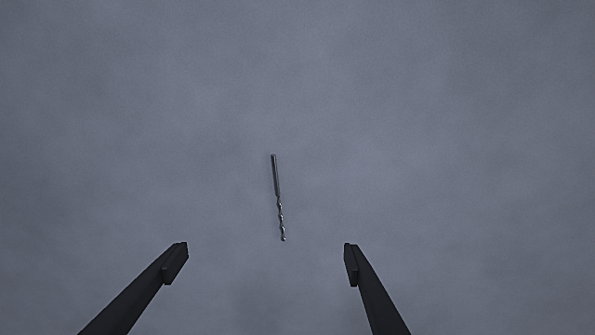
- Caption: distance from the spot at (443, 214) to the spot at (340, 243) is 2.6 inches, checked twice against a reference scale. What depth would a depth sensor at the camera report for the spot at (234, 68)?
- 5.4 inches
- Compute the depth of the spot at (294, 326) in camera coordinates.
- 7.6 inches
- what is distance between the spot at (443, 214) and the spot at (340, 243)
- 2.6 inches
